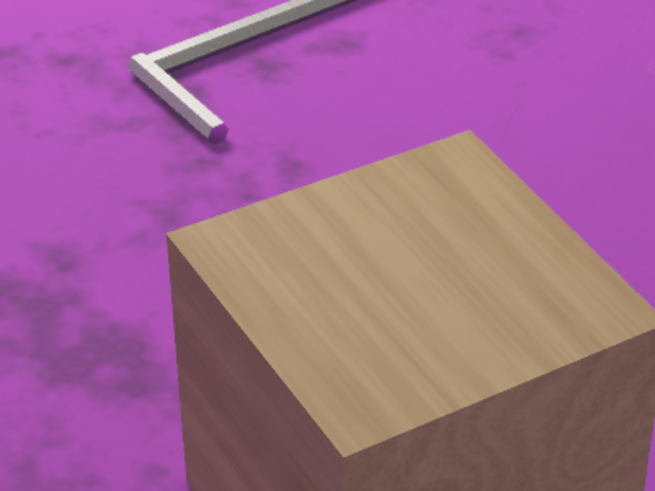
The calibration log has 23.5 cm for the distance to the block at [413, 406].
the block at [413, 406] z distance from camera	23.5 cm.
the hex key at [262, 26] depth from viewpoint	38 cm.
